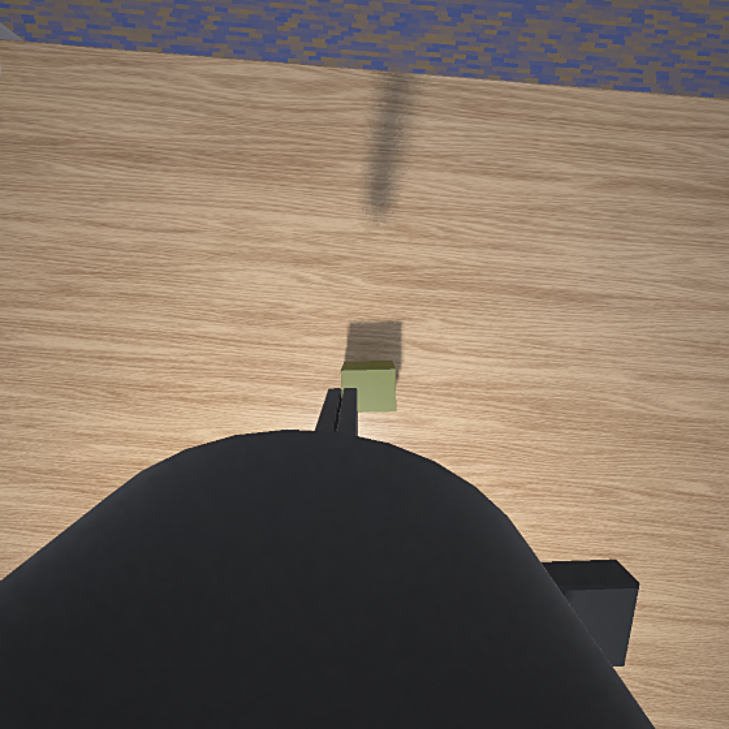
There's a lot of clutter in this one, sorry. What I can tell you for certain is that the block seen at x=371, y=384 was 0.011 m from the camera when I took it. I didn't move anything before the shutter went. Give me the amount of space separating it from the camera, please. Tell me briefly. I think there's been a mix-up: it looks like 0.255 m, not 0.011 m.
